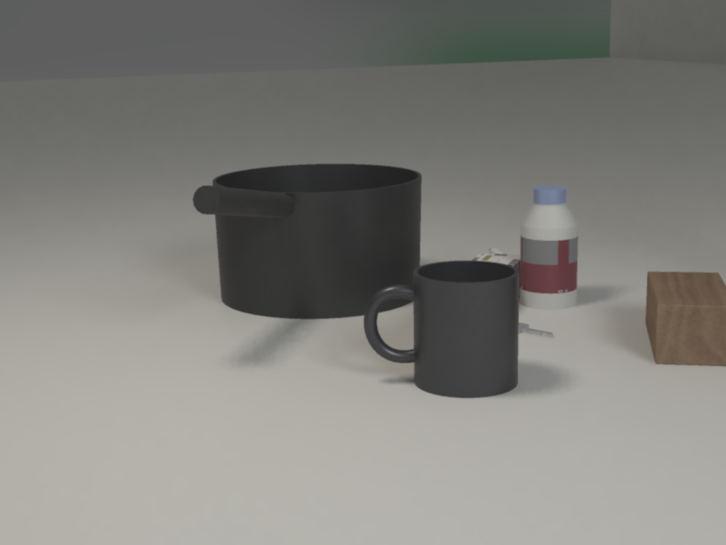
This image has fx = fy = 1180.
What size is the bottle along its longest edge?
11.2 centimeters, roughly.
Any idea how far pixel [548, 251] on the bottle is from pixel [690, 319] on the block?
About 19.5 centimeters, straight-line.
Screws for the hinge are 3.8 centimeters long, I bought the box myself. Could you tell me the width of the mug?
About 11.2 centimeters across.
